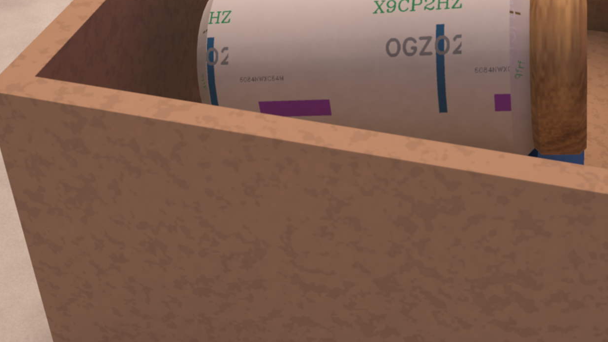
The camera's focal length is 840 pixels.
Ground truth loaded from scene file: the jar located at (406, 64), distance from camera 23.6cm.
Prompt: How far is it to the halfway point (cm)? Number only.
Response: 11.8

